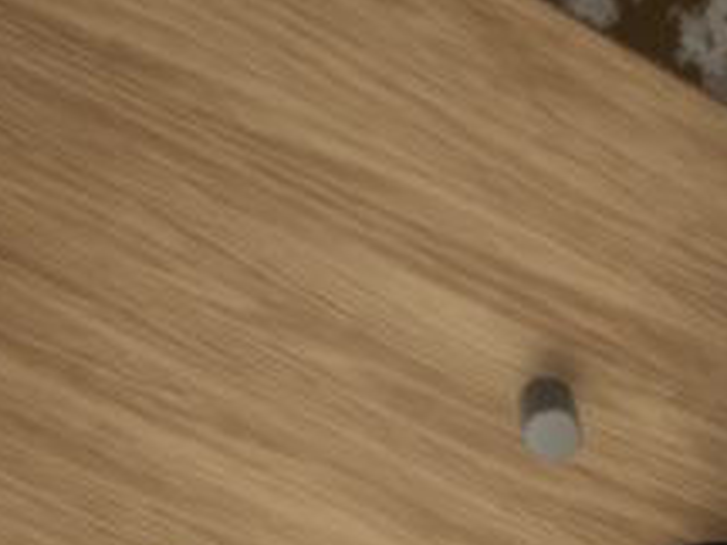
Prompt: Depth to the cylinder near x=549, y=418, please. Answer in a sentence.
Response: Seen from the camera, the cylinder near x=549, y=418 lies at a depth of 435 mm.

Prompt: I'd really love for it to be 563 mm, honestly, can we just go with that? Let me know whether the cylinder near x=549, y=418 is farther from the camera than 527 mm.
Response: no

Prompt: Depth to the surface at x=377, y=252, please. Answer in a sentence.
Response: The surface at x=377, y=252 has a depth from the camera of 452 mm.

